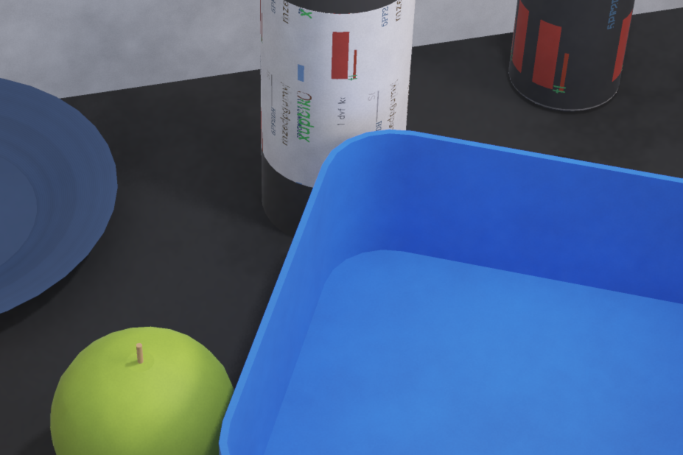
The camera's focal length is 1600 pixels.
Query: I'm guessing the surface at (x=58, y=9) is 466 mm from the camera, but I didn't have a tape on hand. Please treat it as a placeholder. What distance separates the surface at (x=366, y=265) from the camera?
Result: Approximately 834 mm.
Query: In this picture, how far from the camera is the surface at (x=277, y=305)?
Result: Approximately 706 mm.
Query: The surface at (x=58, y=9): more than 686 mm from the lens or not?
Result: Yes.
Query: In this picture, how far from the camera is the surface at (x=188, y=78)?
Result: Approximately 1230 mm.
